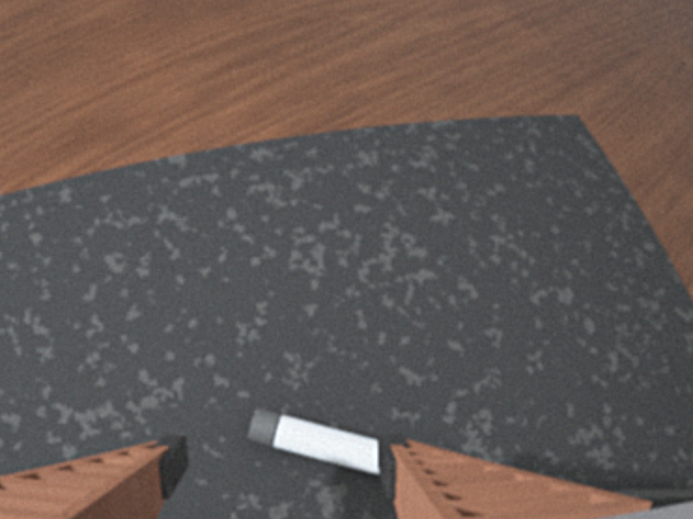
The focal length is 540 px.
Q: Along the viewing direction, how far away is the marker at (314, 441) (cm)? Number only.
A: 20.1
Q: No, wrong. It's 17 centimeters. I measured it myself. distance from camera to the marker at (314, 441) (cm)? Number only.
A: 17
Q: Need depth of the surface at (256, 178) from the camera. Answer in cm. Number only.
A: 23.9
